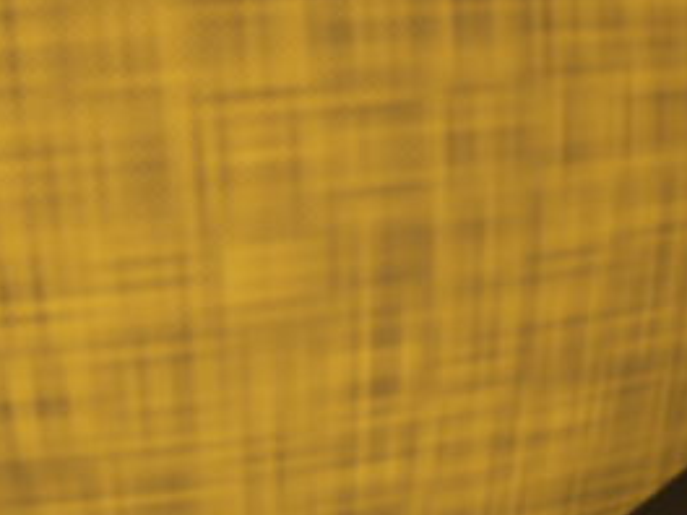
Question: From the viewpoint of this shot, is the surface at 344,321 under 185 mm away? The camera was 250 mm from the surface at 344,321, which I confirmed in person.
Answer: no

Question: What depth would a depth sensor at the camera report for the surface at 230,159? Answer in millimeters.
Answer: about 226 mm

